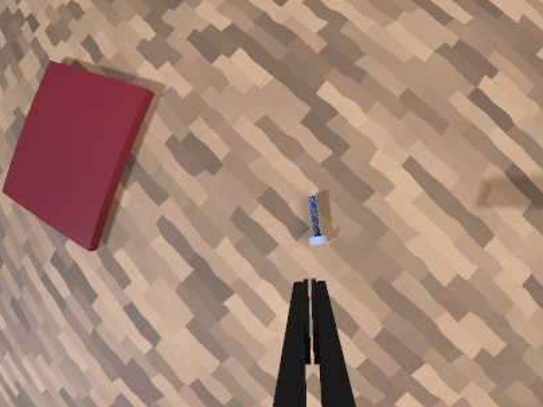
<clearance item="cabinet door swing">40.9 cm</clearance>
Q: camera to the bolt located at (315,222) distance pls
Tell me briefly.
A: Measured from the camera, the bolt located at (315,222) is 17 cm away.
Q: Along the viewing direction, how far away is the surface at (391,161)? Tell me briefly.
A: Measured from the camera, the surface at (391,161) is 16.9 cm away.
